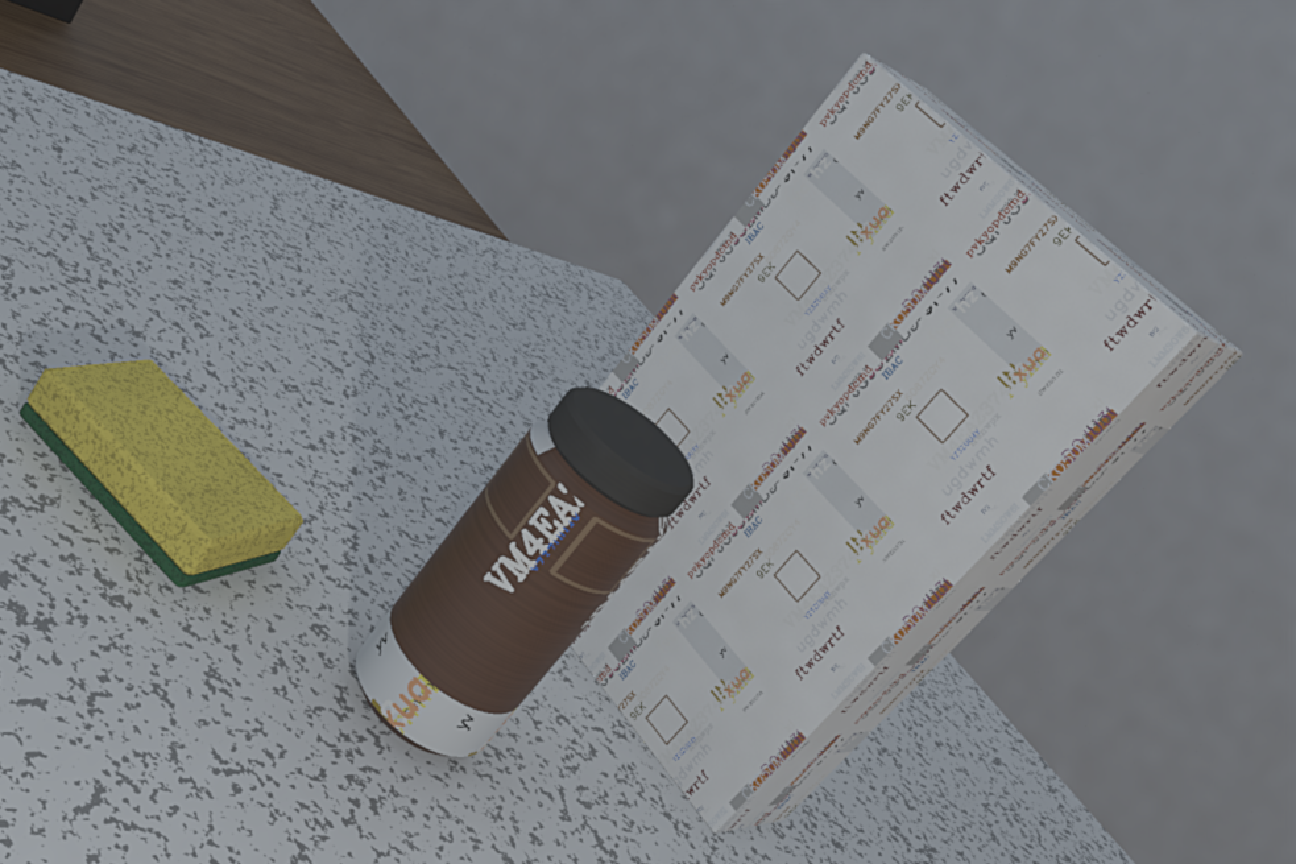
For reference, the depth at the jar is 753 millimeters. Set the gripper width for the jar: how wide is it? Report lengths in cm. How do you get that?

Depth ≈ 75.3 cm (your figure)
Edge pixels: (458, 523), (584, 628)
Apparent span = √((584 - 458)² + (628 - 523)²) = 164 px
Focal length ≈ 1630 px
Actual span = depth · apparent span / focal length = 75.3 · 164 / 1630 = 7.6 cm
